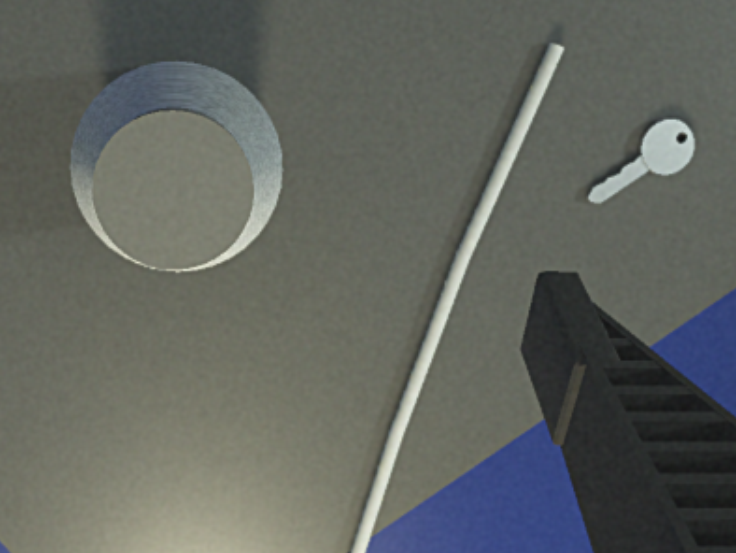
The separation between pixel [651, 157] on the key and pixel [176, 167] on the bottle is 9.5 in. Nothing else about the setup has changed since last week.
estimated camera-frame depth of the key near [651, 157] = 14.4 in
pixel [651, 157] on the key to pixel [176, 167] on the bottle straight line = 9.5 in
